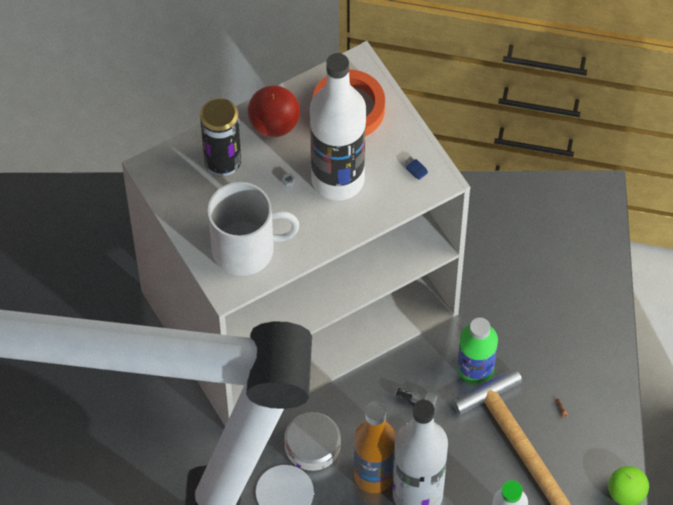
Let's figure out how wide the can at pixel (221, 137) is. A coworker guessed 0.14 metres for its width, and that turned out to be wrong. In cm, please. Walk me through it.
Distance ≈ 343.9 cm
Endpoints: (202, 138), (239, 135)
Apparent size = √((239 - 202)² + (138 - 135)²) = 37 px
Focal length ≈ 2470 px
True size = distance · apparent size / focal length = 343.9 · 37 / 2470 = 5.2 cm
